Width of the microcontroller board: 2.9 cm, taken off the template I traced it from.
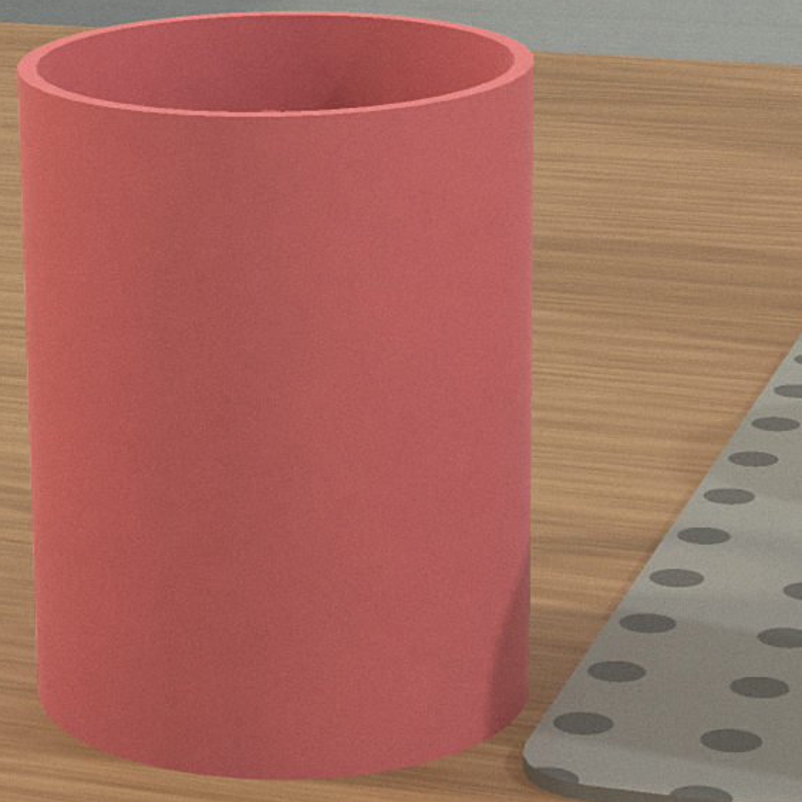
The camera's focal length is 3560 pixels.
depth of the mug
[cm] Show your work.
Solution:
True size ≈ 8.1 cm
Edges: (29, 395), (531, 395)
Apparent size = 531 - 29 = 502 px
Distance = focal length * true size / apparent size = 3560 * 8.1 / 502 = 57.4 cm
